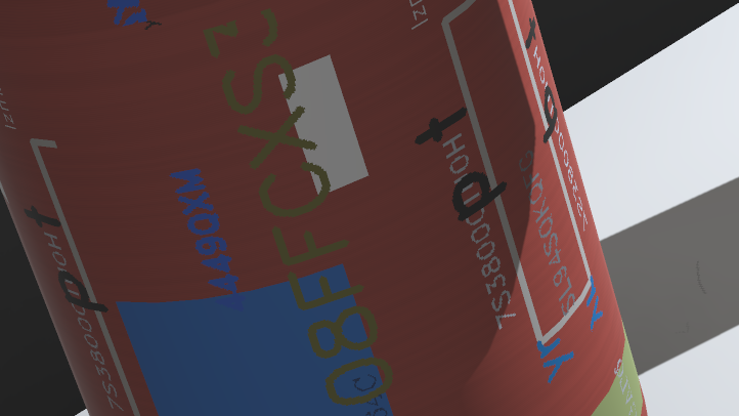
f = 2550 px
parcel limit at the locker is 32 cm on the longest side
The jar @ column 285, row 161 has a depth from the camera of 32 cm.
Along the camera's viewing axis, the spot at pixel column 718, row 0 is 52 cm out.
